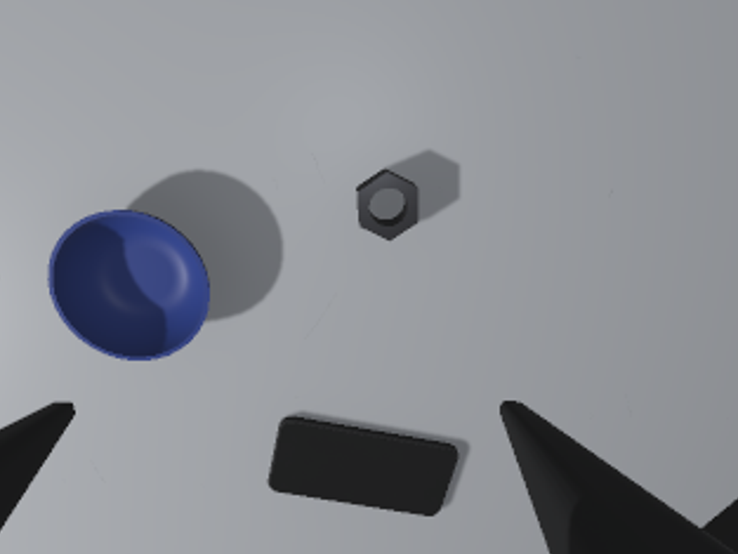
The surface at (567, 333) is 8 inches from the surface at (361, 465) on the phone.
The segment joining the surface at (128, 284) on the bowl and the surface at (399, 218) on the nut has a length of 8 inches.
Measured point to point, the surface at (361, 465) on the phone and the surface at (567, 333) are 8 inches apart.
